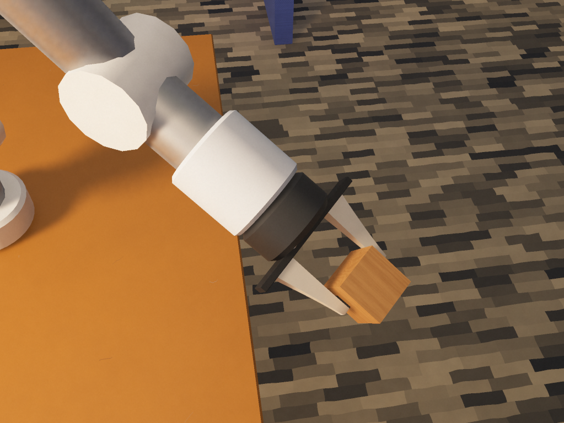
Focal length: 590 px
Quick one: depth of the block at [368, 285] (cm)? About 43.9 centimeters
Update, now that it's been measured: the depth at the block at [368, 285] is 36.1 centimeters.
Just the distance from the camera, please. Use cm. 36.1 centimeters
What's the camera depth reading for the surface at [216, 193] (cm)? About 34.2 centimeters
